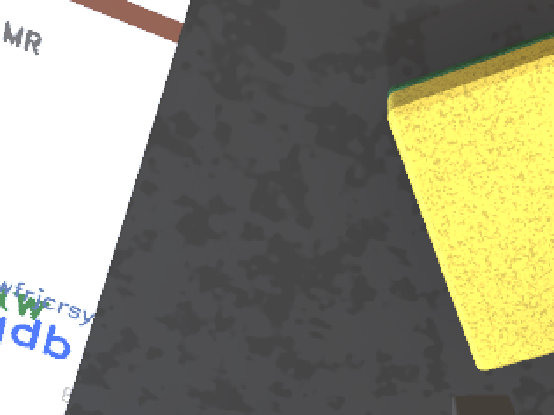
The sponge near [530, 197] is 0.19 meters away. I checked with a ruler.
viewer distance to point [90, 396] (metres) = 0.27
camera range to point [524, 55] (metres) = 0.18
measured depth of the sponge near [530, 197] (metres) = 0.19
